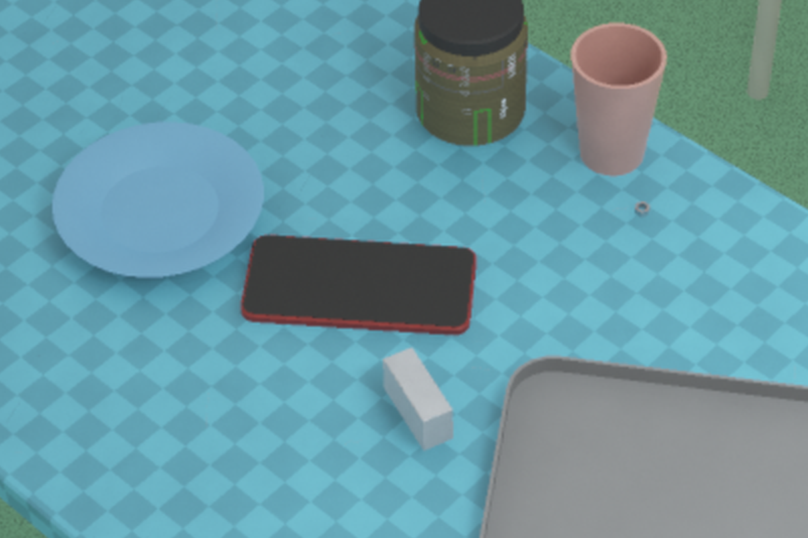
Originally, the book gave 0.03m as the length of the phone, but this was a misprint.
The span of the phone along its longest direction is 0.15m.
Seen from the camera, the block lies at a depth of 1.41m.
